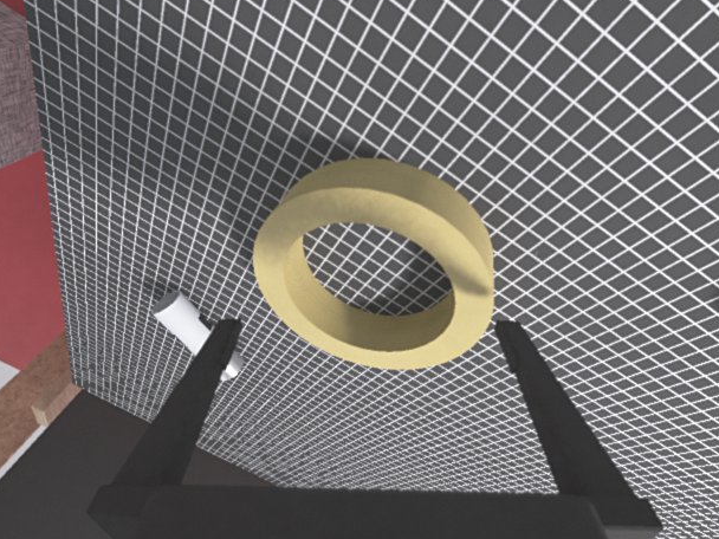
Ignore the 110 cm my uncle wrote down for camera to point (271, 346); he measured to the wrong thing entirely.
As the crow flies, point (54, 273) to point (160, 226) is 257 cm.
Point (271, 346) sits 25 cm from the camera.
